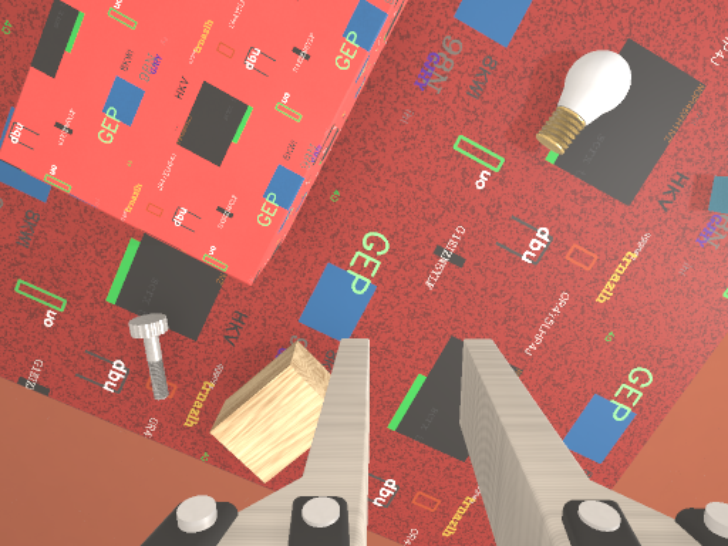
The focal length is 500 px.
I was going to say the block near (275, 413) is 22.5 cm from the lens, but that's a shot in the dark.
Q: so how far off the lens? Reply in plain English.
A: Roughly 26 cm.
